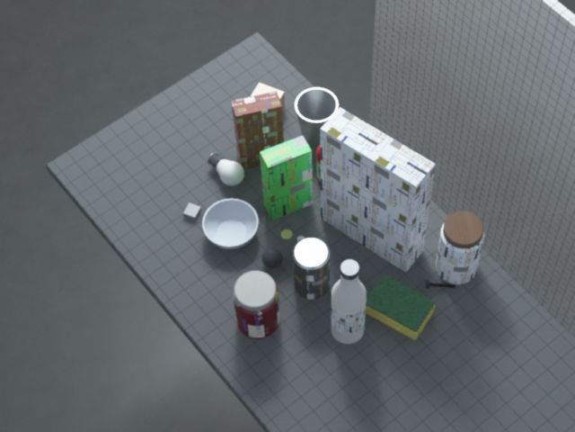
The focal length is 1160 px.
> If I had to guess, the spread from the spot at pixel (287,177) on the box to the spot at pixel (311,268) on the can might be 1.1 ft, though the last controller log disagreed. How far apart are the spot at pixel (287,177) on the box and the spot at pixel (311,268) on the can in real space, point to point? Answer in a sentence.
The vector from the spot at pixel (287,177) on the box to the spot at pixel (311,268) on the can has a length of 0.6 ft.
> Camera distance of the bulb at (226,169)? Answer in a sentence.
The camera is separated from the bulb at (226,169) by 7.4 ft.
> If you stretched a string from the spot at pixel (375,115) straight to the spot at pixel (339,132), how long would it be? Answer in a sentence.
The Euclidean distance from the spot at pixel (375,115) to the spot at pixel (339,132) measures 3.7 ft.
